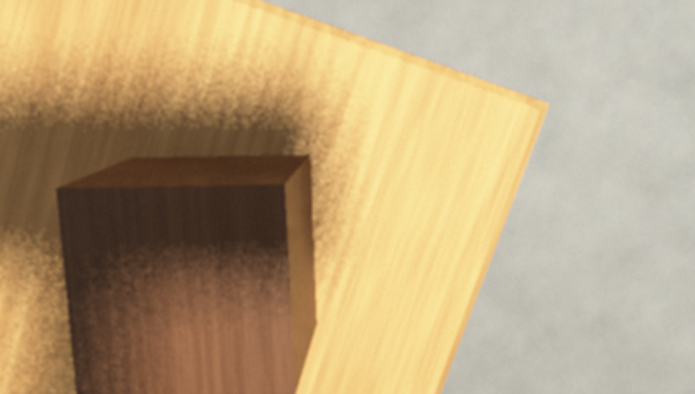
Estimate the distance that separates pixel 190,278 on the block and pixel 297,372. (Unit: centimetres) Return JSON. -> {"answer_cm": 2.8}
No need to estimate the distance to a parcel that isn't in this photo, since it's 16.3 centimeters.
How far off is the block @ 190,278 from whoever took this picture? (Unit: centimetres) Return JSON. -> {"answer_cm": 15.4}
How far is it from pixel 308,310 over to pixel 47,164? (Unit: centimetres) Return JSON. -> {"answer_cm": 7}
